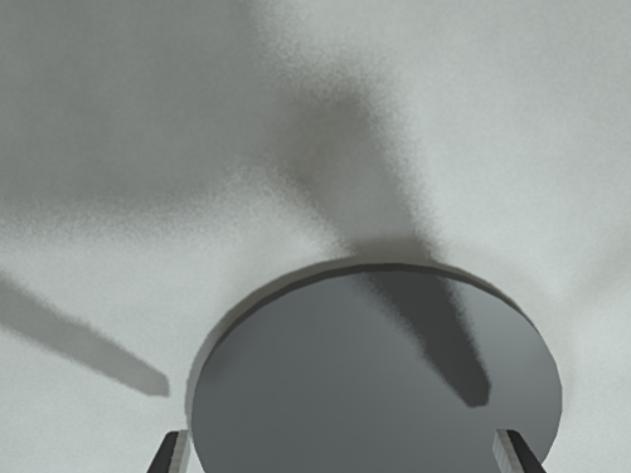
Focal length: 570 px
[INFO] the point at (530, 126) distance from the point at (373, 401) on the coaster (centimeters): 8
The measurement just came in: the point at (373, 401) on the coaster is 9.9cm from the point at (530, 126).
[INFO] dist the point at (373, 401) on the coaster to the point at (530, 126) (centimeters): 9.9
